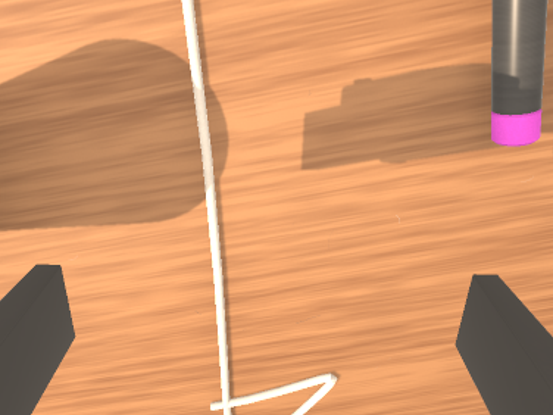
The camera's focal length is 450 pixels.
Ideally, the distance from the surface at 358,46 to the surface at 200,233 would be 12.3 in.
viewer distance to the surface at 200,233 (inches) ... 7.4
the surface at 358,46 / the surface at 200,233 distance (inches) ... 3.7
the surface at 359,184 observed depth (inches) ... 7
